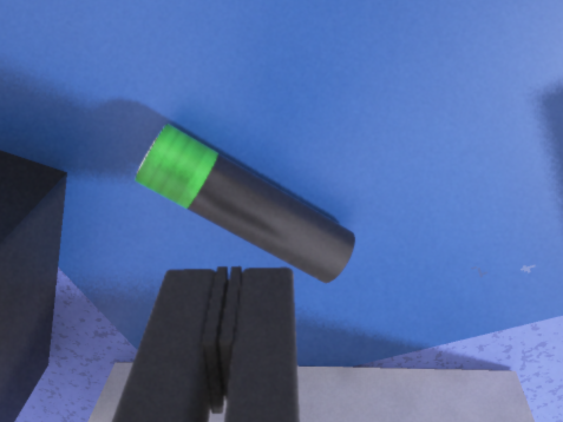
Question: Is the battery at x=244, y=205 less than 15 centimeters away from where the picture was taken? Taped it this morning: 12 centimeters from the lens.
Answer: Yes

